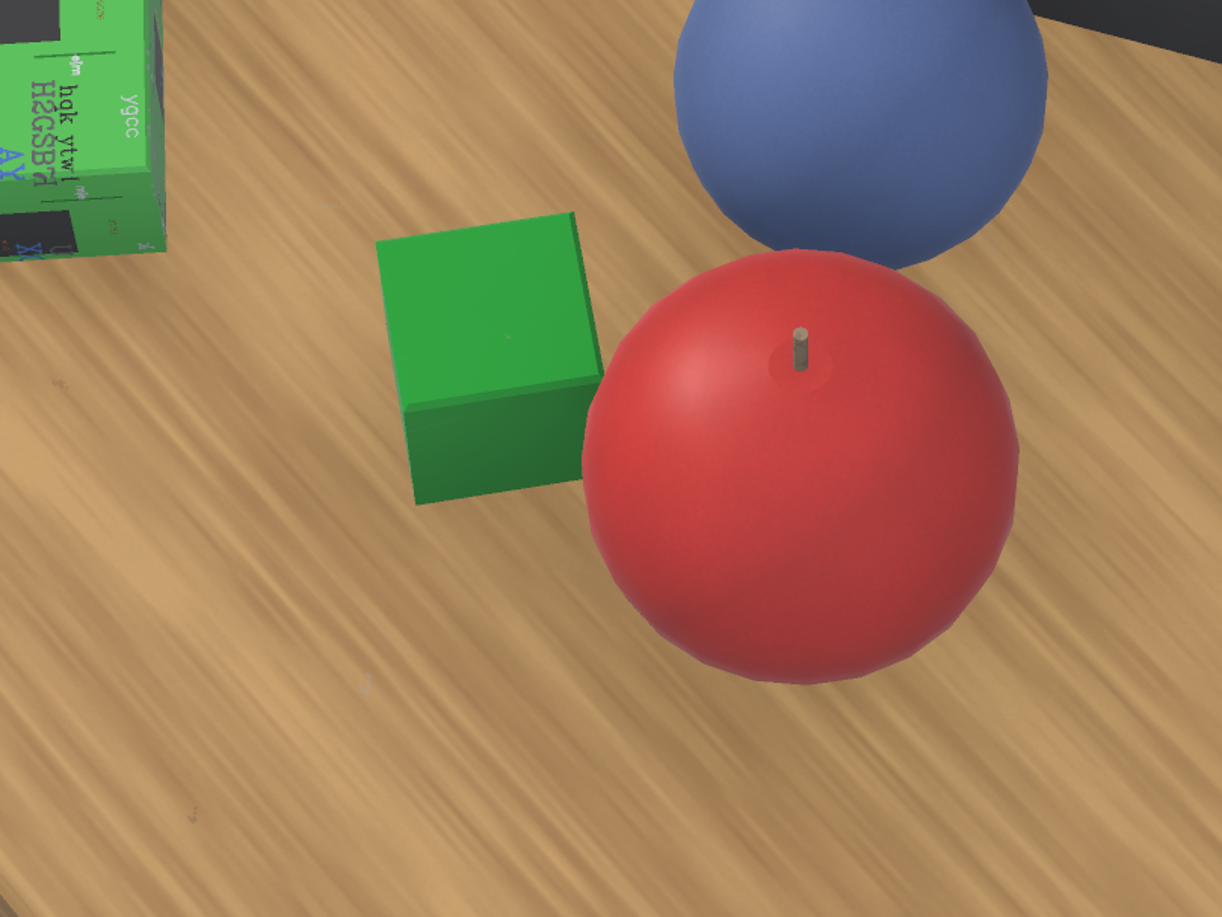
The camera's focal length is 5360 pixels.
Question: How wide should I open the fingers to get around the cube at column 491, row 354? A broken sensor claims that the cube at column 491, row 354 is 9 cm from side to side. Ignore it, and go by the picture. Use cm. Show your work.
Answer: Distance ≈ 92.4 cm
Endpoints: (395, 373), (596, 341)
Size in the image = √((596 − 395)² + (373 − 341)²) = 204 px
True size = distance × size in the image / focal length = 92.4 × 204 / 5360 = 3.5 cm
